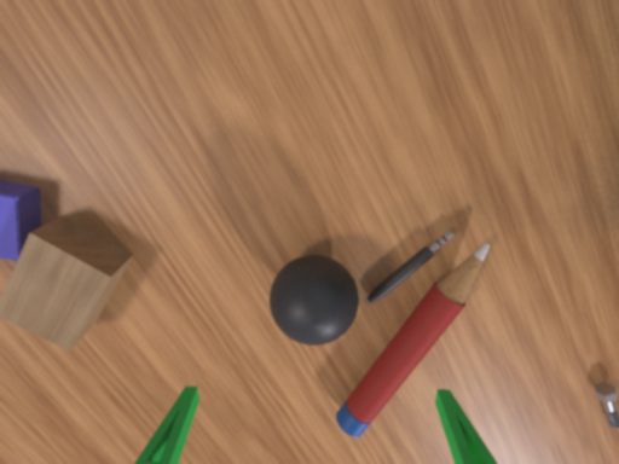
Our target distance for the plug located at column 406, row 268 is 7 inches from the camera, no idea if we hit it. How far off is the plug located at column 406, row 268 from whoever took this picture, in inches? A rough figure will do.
8 inches
